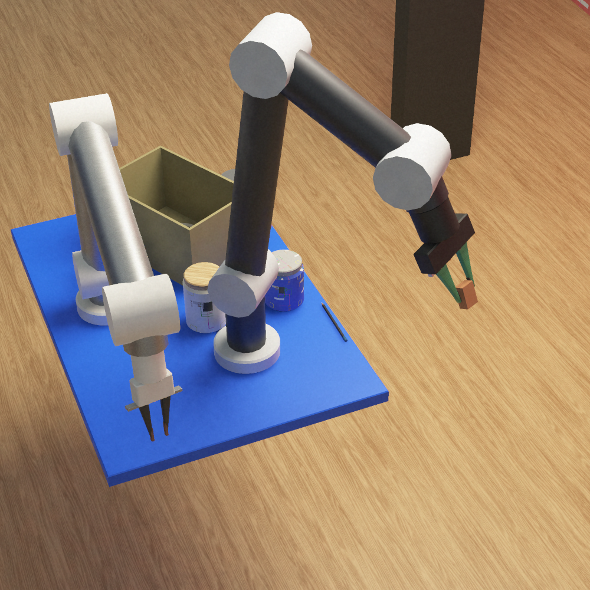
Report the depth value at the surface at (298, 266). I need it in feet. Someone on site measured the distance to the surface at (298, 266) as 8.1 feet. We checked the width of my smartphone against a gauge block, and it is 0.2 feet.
8.1 feet
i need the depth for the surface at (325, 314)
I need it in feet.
Roughly 8.3 feet
